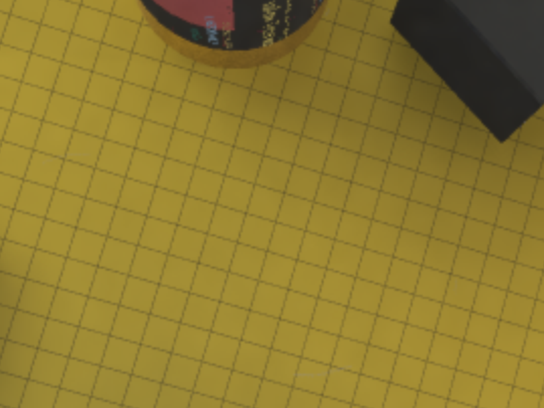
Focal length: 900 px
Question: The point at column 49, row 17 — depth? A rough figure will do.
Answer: 27 cm

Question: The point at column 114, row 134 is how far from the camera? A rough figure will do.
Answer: 27 cm

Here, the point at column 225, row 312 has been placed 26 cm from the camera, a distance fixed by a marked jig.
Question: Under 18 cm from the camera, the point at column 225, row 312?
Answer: no

